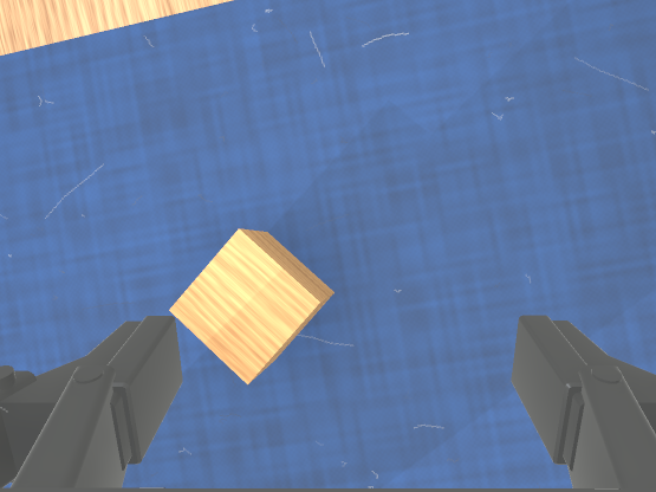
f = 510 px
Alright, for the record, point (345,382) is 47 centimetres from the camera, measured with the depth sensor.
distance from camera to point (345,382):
47 centimetres.
